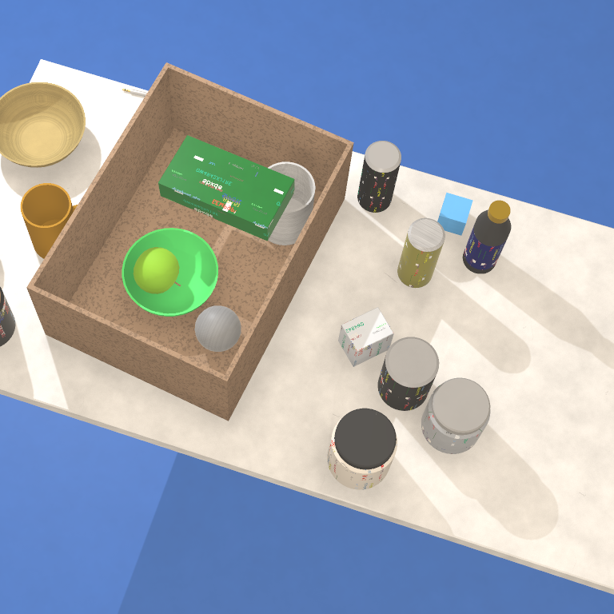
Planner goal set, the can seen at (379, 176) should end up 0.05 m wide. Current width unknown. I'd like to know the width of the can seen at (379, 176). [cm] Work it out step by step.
Distance from the camera ≈ 178.8 cm
Edge pixels: (361, 172), (395, 180)
Apparent size = √((395 - 361)² + (180 - 172)²) = 35 px
Focal length ≈ 1220 px
Real size = distance from the camera · apparent size / focal length = 178.8 · 35 / 1220 = 5.1 cm
